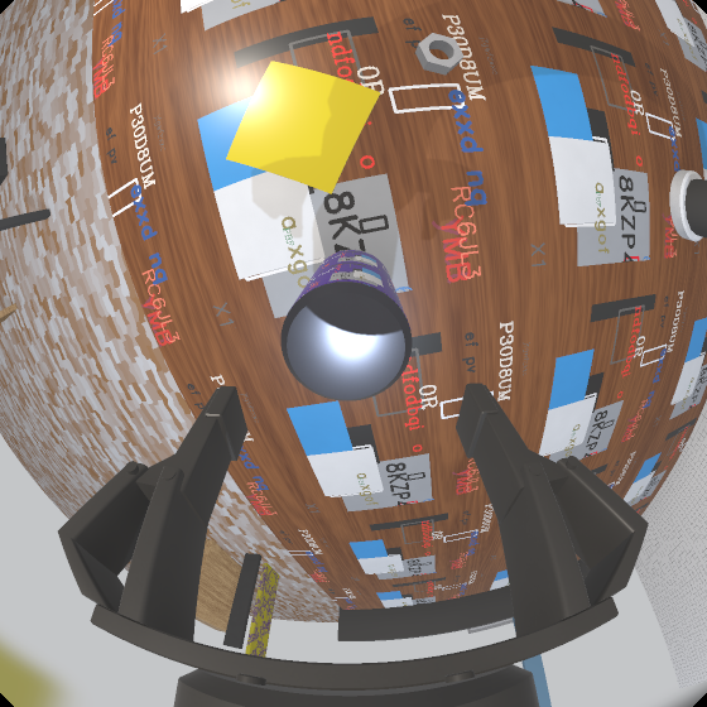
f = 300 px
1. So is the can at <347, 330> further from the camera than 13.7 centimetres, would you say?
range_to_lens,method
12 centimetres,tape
no
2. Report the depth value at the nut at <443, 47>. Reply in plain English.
It's 12.6 centimetres away.
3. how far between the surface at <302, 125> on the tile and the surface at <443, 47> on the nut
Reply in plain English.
Straight line: 11.7 centimetres.
